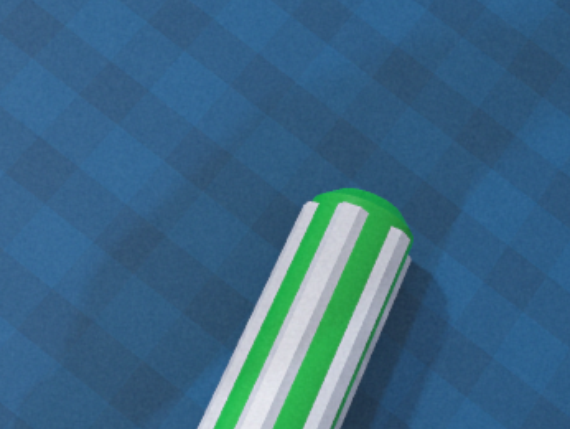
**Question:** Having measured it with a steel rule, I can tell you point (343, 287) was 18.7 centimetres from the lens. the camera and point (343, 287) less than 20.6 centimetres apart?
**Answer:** yes

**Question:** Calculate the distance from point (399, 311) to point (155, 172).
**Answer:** 7 centimetres

